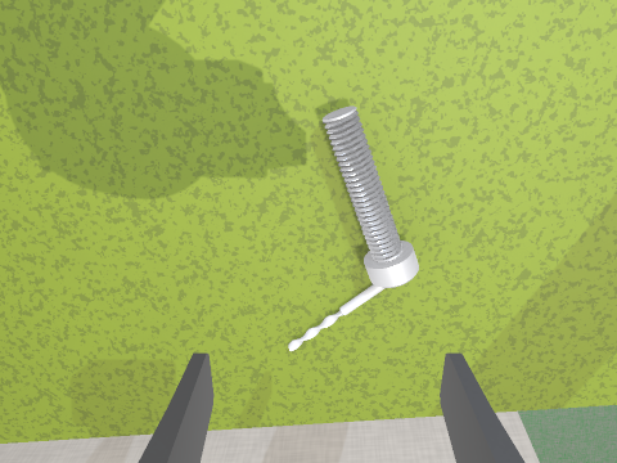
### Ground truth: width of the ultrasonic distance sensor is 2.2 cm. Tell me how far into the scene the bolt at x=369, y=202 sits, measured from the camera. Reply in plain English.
21.5 cm or so.

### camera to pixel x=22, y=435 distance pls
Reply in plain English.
I'd say 32.1 cm.

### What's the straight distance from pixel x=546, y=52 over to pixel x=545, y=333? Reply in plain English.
14.9 cm

